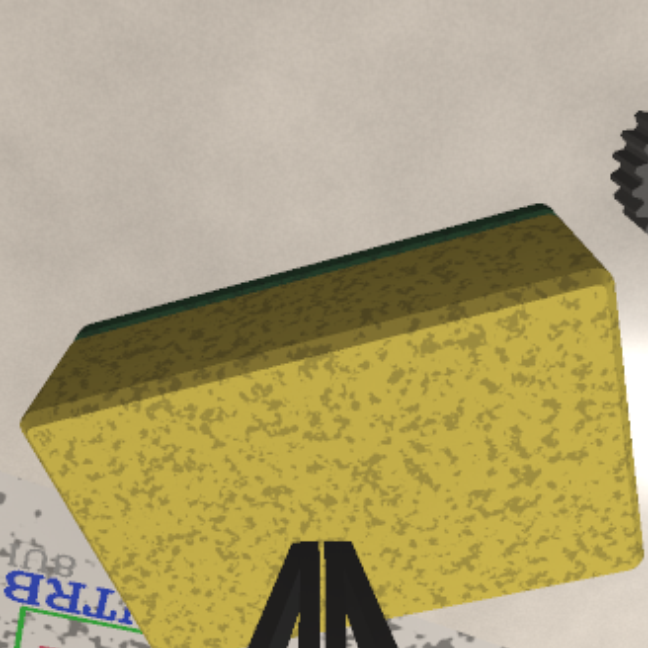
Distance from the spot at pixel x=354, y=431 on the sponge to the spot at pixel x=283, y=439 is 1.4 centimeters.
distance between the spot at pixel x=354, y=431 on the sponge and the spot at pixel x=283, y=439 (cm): 1.4
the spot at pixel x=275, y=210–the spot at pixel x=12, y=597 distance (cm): 14.9
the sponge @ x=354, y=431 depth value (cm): 13.7
